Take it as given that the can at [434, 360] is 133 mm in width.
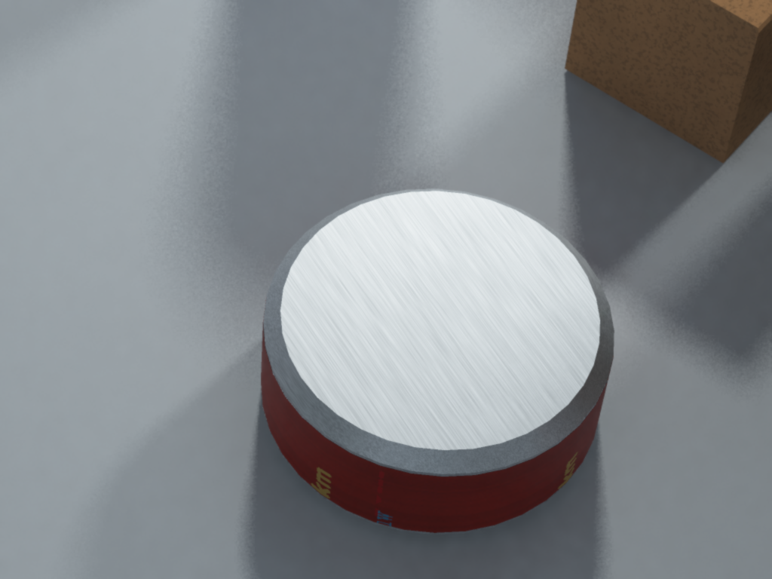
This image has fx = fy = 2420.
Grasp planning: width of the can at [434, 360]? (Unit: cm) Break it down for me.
Actual size = 13.3 cm (given)
There's nothing to calculate: the width is 13.3 cm.
